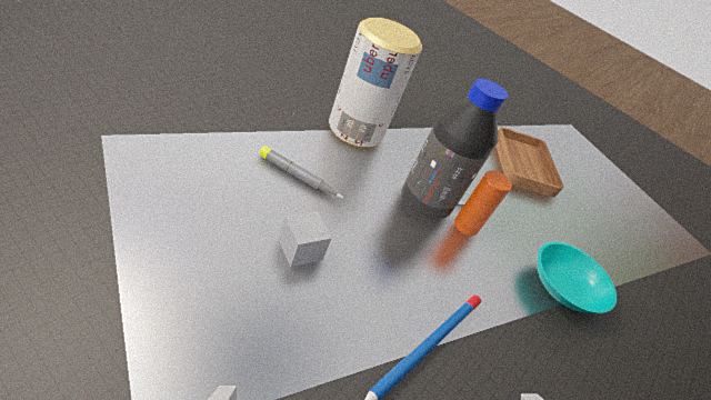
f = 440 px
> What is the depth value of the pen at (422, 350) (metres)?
0.322 meters.
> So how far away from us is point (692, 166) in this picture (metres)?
0.74 meters.
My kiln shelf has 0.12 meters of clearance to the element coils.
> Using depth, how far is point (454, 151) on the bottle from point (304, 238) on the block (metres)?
0.154 meters.
